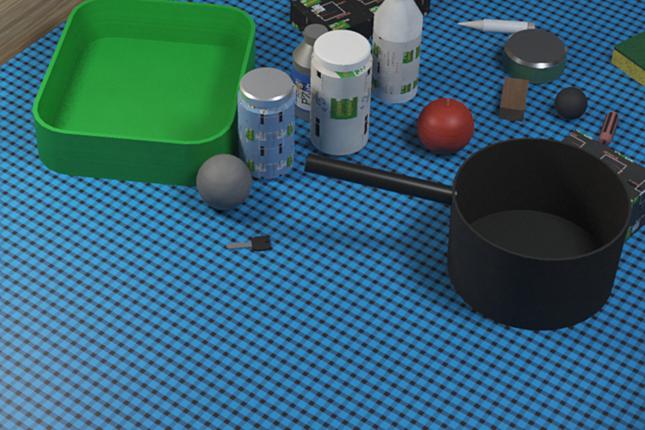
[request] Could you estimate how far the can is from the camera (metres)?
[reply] Around 1.99 m
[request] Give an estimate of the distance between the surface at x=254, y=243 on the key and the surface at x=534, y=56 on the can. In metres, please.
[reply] Around 0.49 m
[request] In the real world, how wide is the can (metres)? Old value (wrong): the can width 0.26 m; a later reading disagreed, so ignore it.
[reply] Around 0.08 m
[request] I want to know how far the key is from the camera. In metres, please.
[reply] Around 1.76 m
